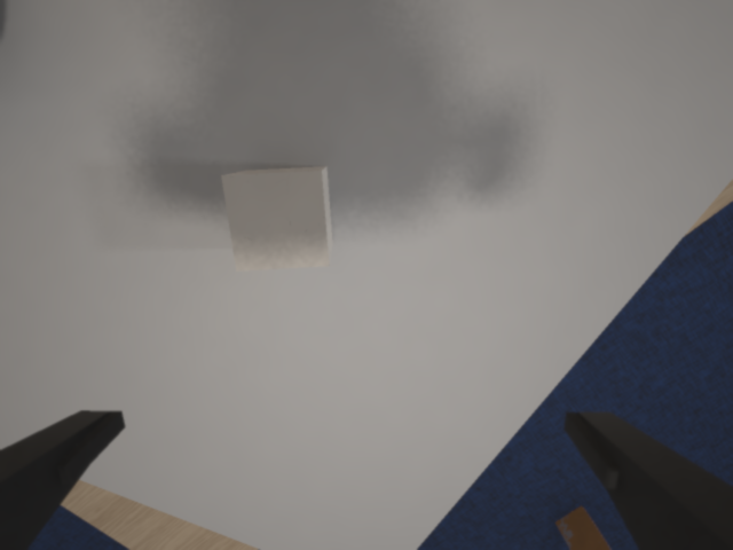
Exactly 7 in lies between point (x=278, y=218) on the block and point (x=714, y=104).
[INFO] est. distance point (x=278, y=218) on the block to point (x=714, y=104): 7 in.
